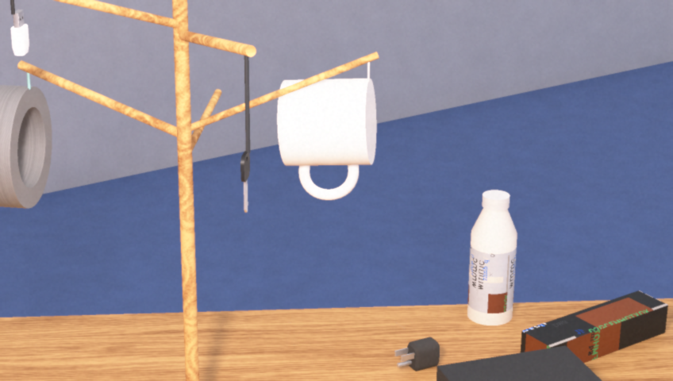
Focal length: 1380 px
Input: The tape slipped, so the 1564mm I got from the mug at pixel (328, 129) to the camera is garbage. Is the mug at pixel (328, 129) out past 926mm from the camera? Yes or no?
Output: yes
